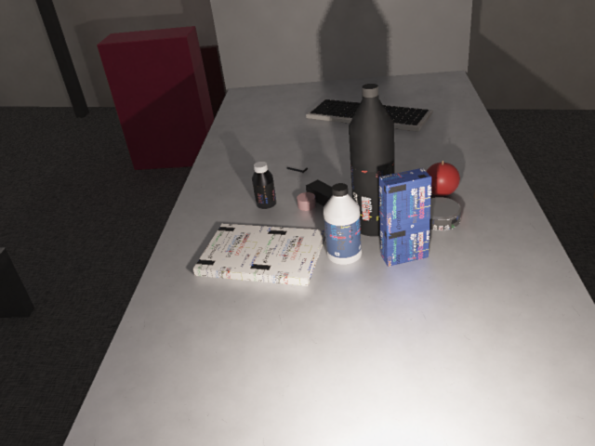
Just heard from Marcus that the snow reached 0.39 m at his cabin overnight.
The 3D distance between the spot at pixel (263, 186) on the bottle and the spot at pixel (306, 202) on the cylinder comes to 0.104 m.
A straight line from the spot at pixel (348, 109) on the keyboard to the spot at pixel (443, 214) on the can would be 0.662 m long.
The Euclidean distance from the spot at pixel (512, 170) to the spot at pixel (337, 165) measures 0.429 m.
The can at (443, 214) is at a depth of 1.138 m.
